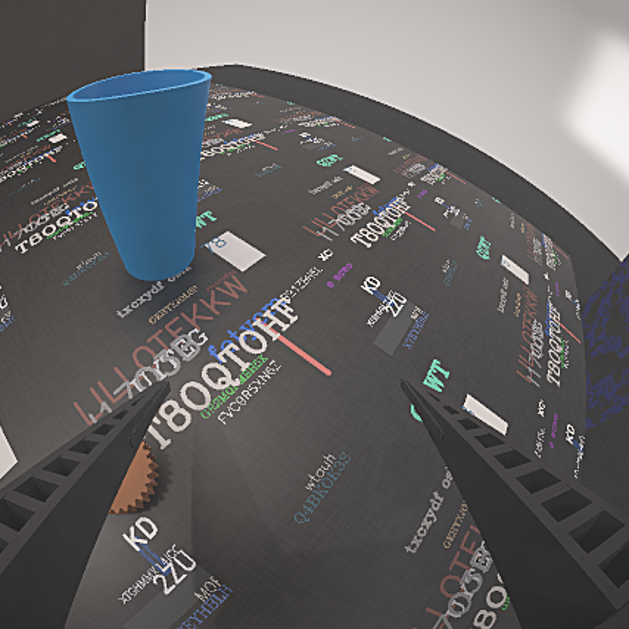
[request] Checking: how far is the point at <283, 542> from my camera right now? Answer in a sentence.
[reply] The camera is 4 inches from the point at <283, 542>.
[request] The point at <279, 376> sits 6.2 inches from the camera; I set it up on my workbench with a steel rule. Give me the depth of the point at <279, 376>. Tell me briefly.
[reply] 6.2 inches from the camera.
